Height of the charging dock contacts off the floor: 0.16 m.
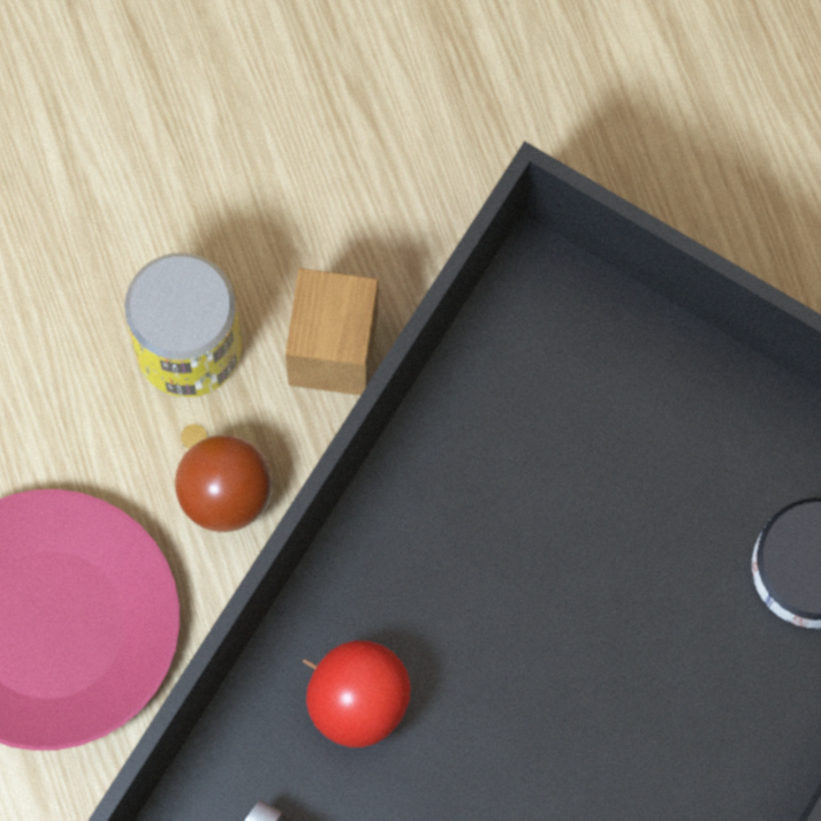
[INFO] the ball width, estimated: 0.07 m
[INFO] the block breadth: 0.06 m
